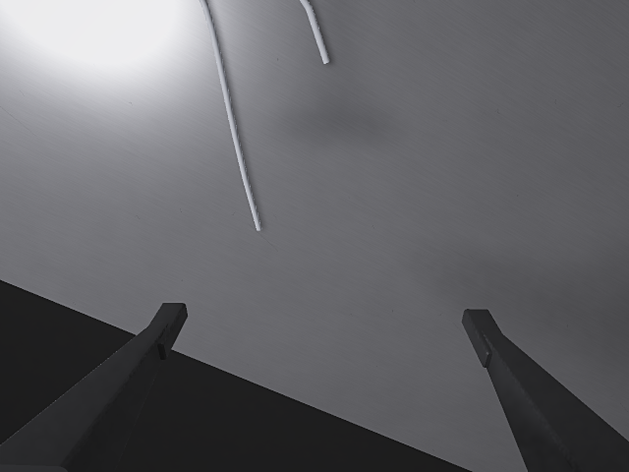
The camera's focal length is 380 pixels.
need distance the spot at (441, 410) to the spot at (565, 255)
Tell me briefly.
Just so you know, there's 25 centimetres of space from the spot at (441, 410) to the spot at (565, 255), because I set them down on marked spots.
Straight line: 25 centimetres.
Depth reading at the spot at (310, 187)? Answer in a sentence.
The depth is 37 centimetres.
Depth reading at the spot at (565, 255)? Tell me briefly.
Depth: 39 centimetres.
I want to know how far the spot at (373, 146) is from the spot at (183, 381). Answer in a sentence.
I get 195 centimetres.
